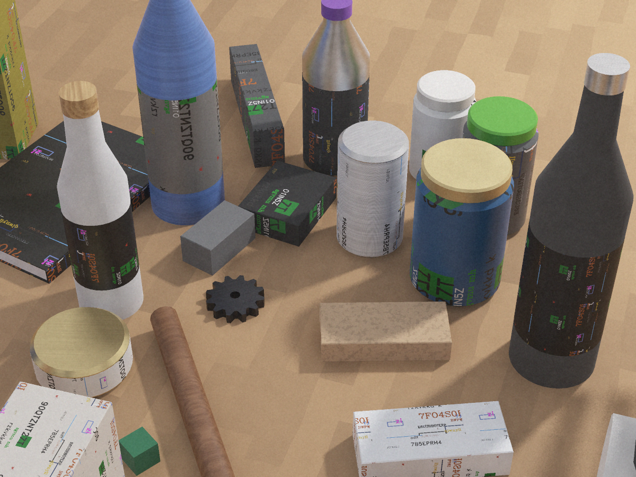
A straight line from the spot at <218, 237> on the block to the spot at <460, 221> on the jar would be 24 centimeters long.
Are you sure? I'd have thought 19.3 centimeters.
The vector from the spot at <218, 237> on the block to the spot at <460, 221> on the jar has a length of 24 centimeters.
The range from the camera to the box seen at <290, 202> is 112.4 centimeters.
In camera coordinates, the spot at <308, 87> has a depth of 112.5 centimeters.
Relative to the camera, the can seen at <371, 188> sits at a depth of 104.1 centimeters.
